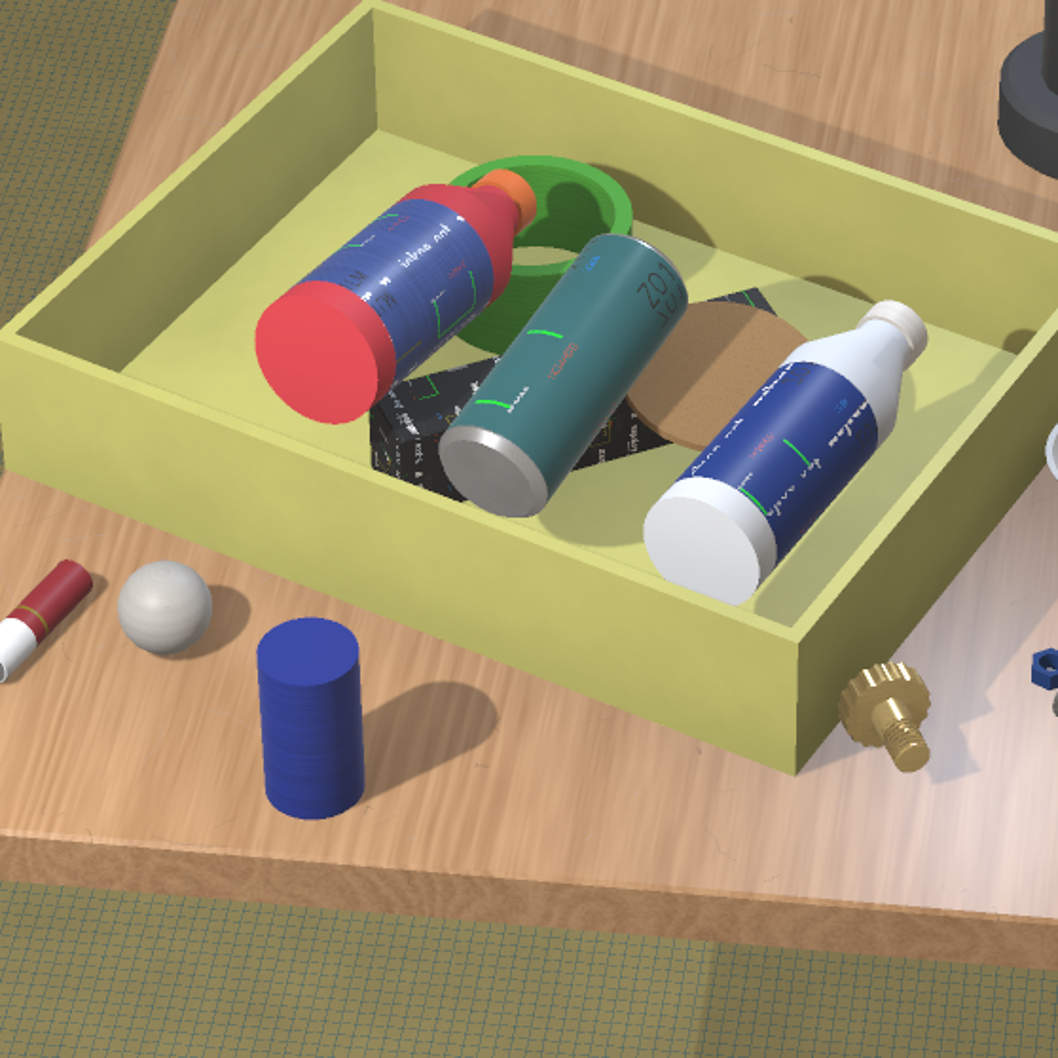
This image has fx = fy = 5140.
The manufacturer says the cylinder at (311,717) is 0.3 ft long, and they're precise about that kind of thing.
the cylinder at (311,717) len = 0.3 ft
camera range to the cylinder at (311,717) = 7.4 ft
